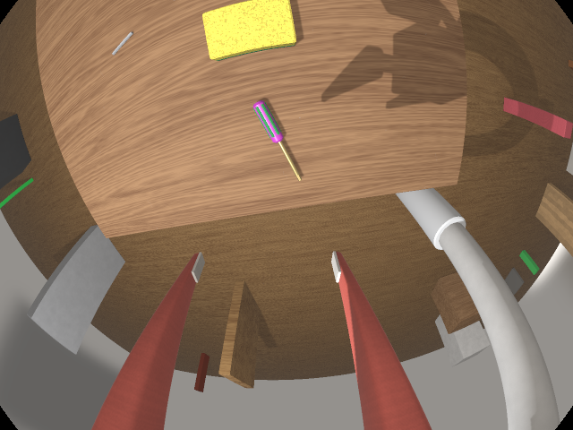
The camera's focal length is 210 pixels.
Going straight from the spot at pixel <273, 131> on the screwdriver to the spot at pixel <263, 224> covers 90 centimetres.
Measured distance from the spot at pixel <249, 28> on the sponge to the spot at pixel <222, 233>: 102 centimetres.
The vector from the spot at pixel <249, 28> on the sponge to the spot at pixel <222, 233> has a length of 102 centimetres.
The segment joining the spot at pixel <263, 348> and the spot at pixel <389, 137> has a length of 239 centimetres.
